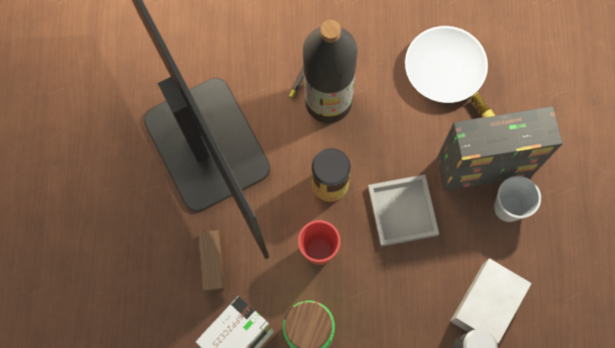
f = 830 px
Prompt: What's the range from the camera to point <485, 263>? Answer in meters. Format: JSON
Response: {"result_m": 1.42}

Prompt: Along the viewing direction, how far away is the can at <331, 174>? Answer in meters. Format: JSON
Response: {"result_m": 1.39}

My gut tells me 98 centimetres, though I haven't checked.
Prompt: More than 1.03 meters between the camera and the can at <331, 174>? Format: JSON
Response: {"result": true}

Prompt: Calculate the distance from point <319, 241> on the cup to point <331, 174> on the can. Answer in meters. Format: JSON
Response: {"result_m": 0.15}

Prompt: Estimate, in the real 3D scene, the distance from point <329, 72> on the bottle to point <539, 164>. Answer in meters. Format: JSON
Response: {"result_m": 0.41}

